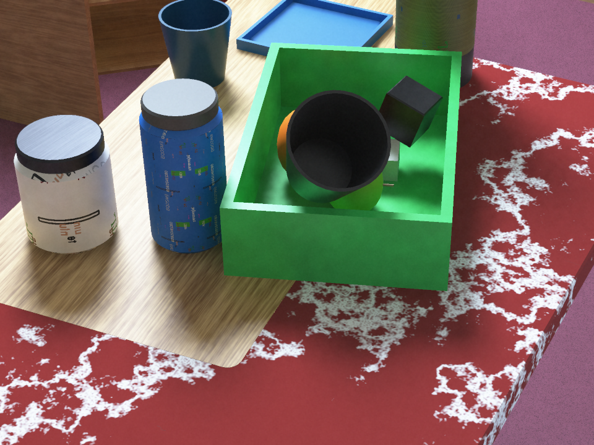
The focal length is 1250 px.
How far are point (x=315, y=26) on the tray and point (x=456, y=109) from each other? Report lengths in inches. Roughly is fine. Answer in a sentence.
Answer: I get 14 in.
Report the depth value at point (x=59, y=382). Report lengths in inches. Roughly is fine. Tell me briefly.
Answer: 40 in from the camera.
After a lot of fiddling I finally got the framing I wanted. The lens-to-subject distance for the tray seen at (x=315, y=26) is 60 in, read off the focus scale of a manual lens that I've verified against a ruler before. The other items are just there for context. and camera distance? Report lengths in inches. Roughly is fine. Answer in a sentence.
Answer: The camera is 60 in from the tray seen at (x=315, y=26).
